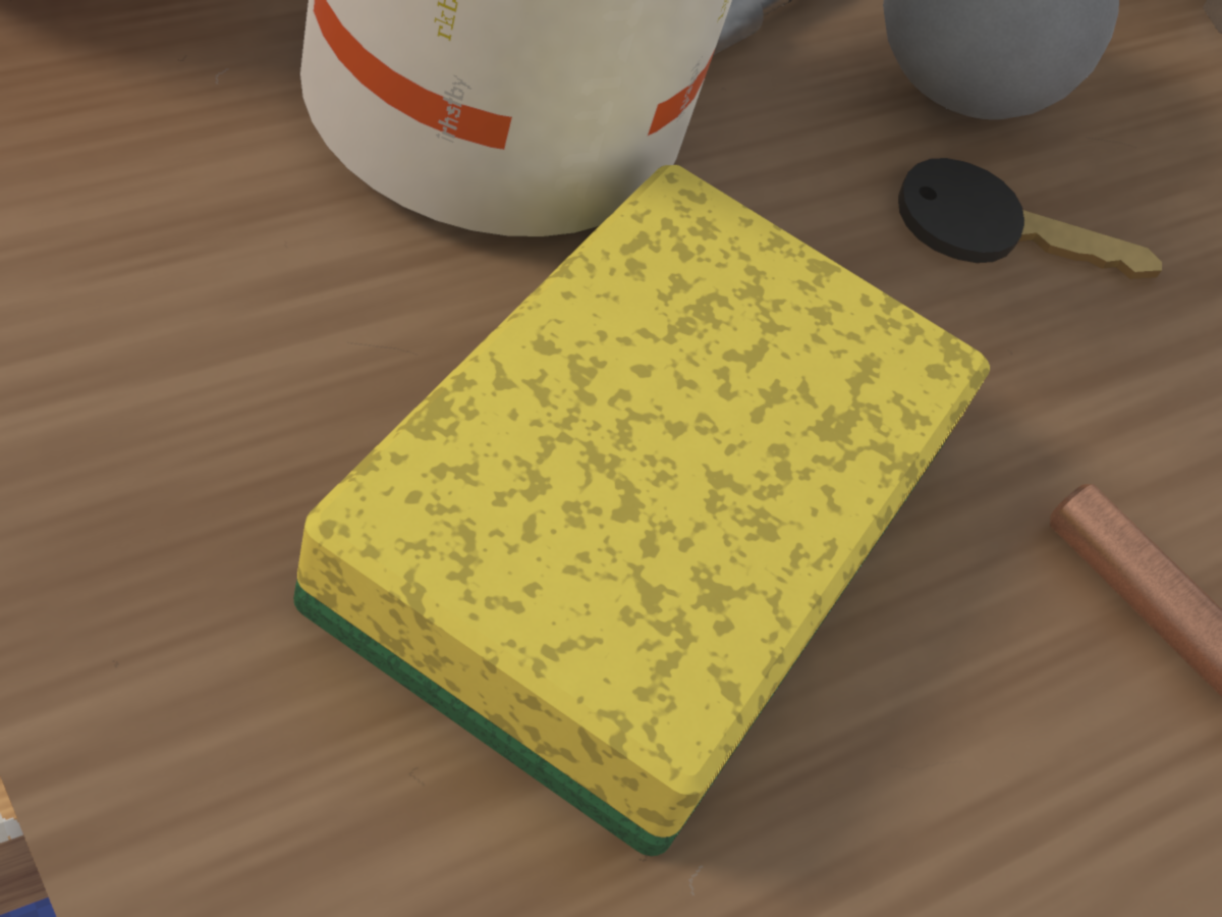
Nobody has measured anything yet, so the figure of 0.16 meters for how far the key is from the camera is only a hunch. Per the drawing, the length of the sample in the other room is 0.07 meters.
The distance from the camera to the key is 0.36 meters.
